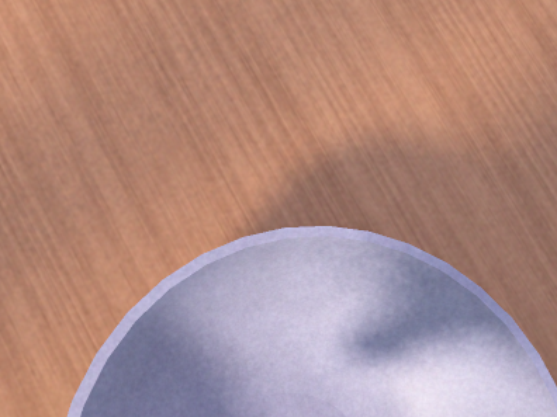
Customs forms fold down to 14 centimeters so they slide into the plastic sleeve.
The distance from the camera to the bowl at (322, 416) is 22 centimeters.
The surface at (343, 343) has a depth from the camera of 22 centimeters.
